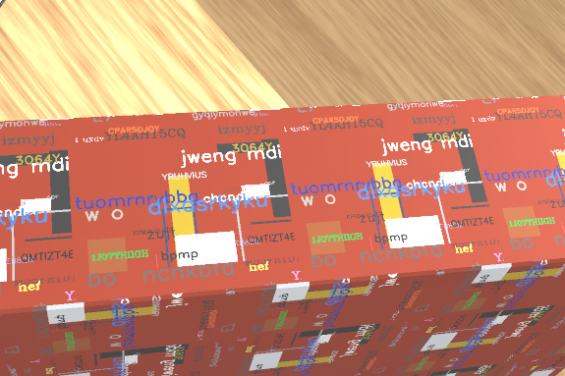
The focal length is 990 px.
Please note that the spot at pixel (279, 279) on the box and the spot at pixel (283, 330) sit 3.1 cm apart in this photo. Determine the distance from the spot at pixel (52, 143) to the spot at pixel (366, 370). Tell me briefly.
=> It comes to 12.4 cm.
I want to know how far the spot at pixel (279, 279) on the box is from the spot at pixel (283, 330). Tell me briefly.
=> 3.1 cm
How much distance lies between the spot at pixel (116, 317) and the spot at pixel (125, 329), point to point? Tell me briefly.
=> 0.9 cm
